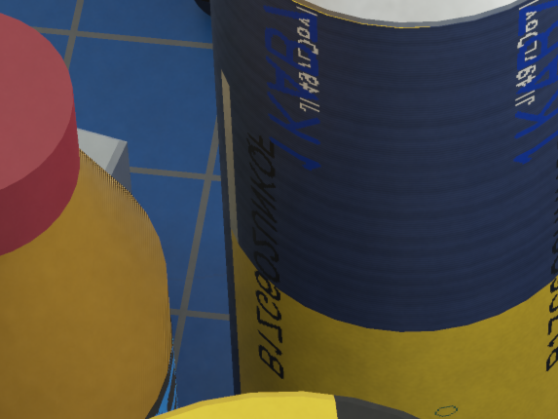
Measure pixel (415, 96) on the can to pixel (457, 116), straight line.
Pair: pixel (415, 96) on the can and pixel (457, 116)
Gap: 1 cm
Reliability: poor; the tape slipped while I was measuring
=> 0.7 cm
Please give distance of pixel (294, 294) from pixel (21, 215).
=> 7.1 cm
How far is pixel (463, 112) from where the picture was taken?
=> 50.5 cm
